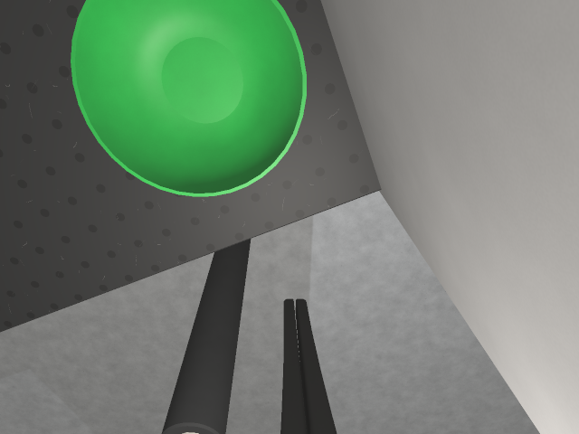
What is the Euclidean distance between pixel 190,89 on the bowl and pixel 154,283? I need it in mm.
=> It's about 1222 millimetres.
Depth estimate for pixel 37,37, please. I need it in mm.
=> Depth: 297 millimetres.
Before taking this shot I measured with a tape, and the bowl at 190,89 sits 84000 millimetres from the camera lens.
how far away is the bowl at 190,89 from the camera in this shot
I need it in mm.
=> It looks closer to 316 millimetres, so I'd double-check that 84000 millimetres.
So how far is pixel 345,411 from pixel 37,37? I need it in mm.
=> It comes to 1872 millimetres.
